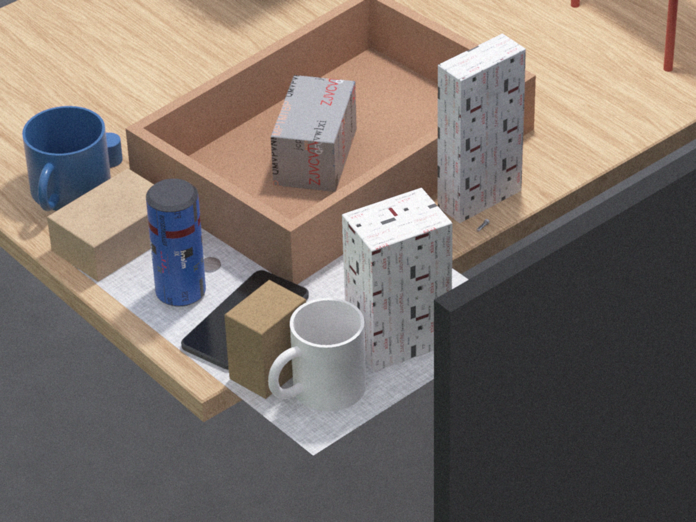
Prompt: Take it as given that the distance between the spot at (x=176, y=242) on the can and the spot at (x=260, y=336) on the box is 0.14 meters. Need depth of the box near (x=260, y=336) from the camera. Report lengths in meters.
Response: Roughly 1.91 meters

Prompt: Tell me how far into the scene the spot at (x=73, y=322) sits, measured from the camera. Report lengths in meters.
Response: Roughly 3.2 meters

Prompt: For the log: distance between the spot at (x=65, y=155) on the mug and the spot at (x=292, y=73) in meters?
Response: Roughly 0.27 meters

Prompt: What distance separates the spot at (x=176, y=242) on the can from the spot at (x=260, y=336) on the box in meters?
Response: 0.14 meters

